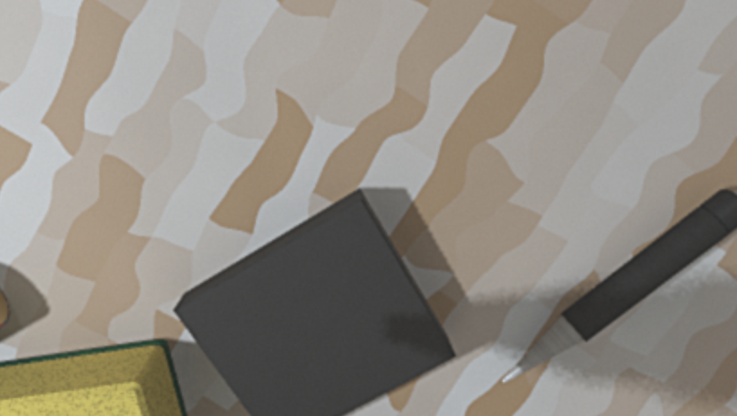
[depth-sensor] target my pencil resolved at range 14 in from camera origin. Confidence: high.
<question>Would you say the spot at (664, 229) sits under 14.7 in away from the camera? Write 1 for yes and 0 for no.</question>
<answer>1</answer>
